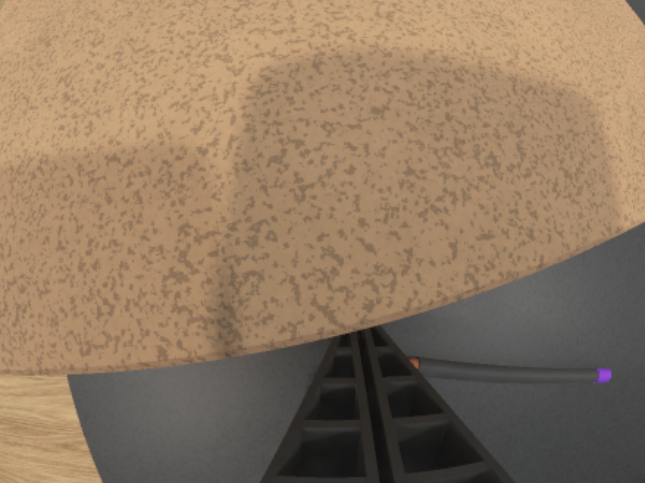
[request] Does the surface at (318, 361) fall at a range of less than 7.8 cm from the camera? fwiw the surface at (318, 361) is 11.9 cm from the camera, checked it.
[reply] No.
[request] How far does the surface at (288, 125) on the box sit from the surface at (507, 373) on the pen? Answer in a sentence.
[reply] The straight-line distance between the surface at (507, 373) on the pen and the surface at (288, 125) on the box is 13.4 cm.
